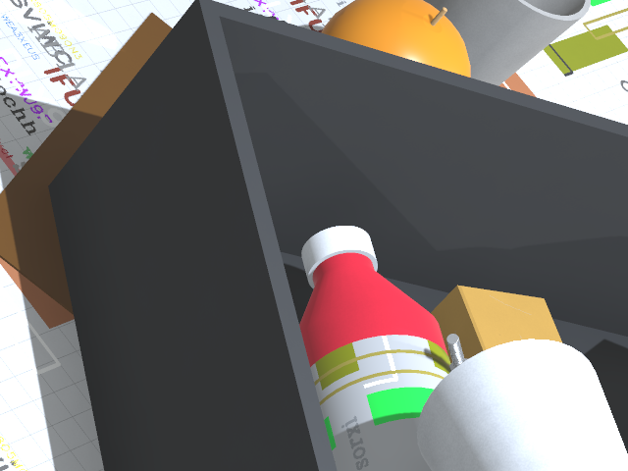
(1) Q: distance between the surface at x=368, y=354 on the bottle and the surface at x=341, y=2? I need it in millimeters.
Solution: 309mm
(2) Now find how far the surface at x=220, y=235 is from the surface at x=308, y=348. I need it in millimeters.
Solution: 103mm
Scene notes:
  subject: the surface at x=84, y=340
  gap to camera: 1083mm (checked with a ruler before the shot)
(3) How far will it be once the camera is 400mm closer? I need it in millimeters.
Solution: 683mm
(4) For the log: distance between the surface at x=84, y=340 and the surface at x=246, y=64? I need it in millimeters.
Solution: 127mm
